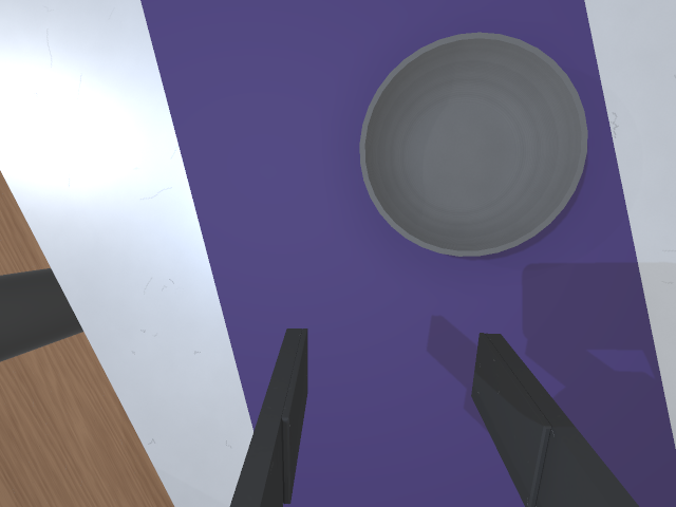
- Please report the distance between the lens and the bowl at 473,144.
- Close to 0.233 m.
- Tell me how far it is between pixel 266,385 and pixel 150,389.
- Approximately 0.089 m.
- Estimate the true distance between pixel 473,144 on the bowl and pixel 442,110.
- It comes to 0.028 m.
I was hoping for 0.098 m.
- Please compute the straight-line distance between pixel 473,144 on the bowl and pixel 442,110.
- Approximately 0.028 m.
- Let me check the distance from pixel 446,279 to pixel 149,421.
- roughly 0.237 m
